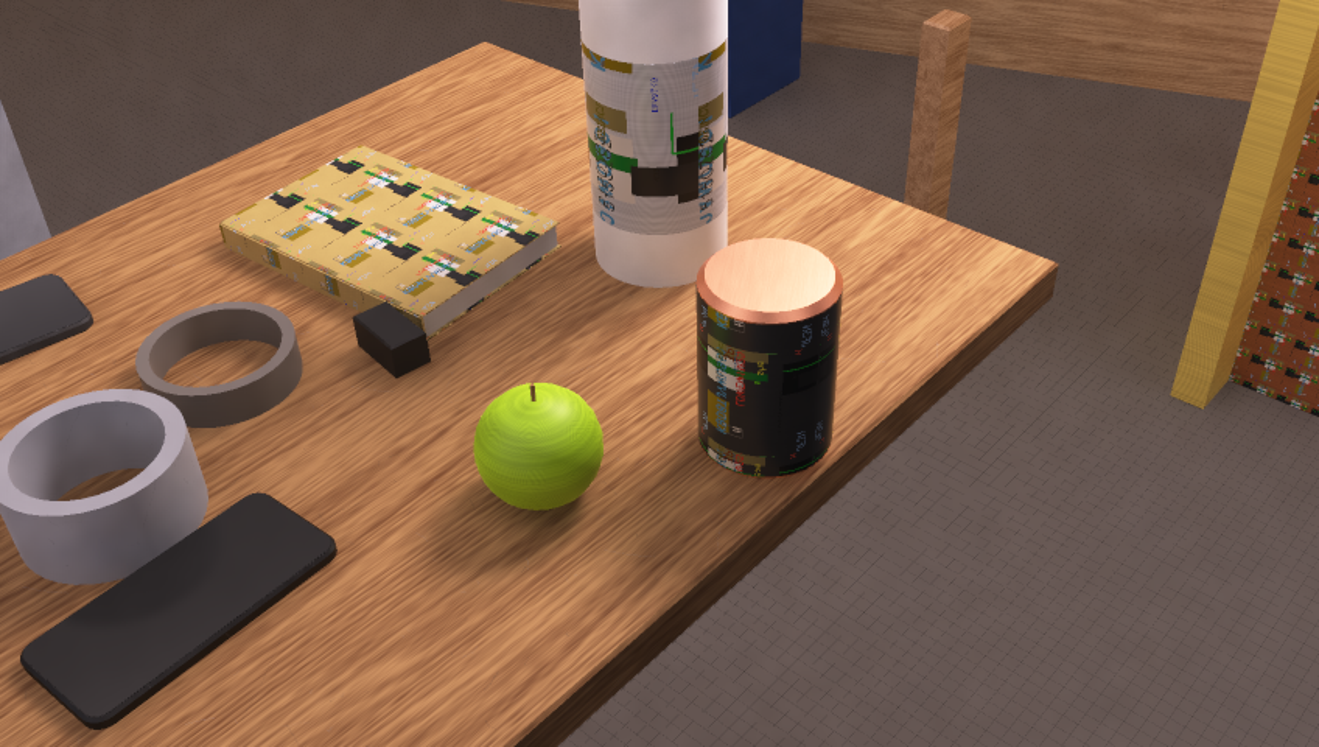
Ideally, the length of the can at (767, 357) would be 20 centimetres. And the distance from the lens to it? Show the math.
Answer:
Physical size ≈ 12.6 cm
Endpoints: (769, 238), (769, 478)
Size in the image = 478 − 238 = 240 px
Focal length ≈ 1310 px
Distance = focal length × physical size / size in the image = 1310 × 12.6 / 240 = 68.8 cm
